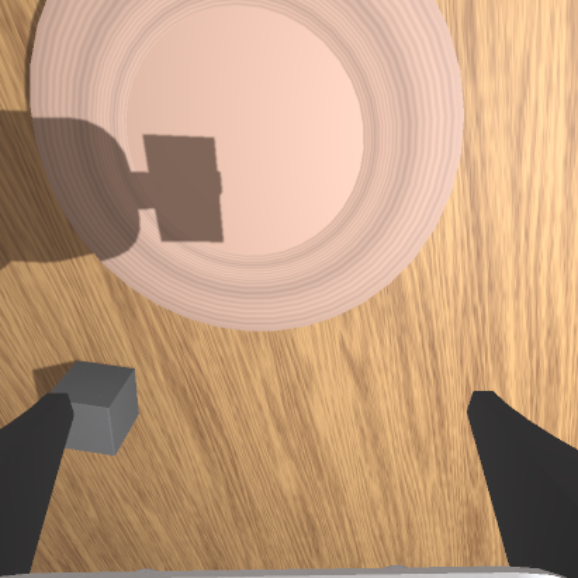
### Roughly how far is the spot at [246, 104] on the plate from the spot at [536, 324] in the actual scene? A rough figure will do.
~23 cm

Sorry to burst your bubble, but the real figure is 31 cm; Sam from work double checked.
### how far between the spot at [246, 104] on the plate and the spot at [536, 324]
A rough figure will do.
31 cm

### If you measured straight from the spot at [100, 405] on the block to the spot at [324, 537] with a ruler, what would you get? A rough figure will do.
~33 cm

